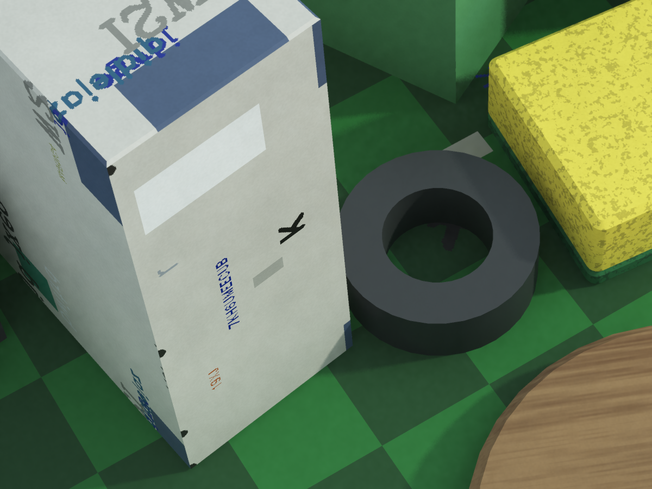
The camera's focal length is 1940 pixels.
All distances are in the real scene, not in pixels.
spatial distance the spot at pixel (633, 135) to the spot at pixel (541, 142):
26 mm
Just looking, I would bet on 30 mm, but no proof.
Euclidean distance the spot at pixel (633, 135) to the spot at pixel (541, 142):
26 mm
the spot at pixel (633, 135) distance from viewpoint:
554 mm
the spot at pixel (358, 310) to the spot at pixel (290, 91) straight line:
129 mm
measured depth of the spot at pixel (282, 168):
464 mm
